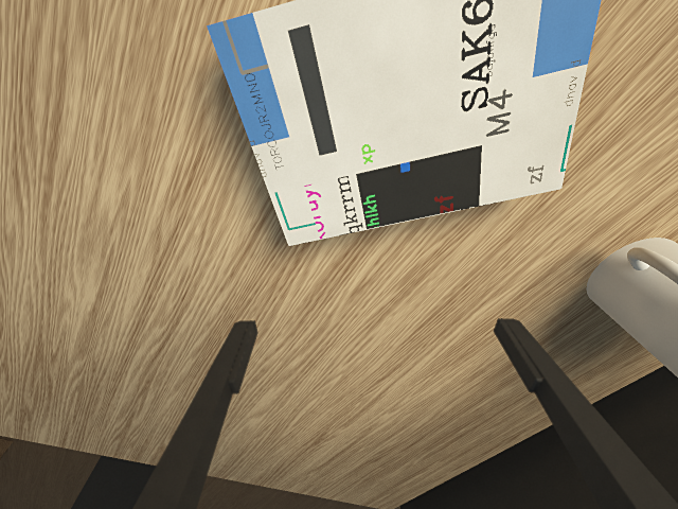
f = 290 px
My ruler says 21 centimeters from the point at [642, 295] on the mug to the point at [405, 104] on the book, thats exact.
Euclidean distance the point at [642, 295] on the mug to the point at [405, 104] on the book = 21 centimeters
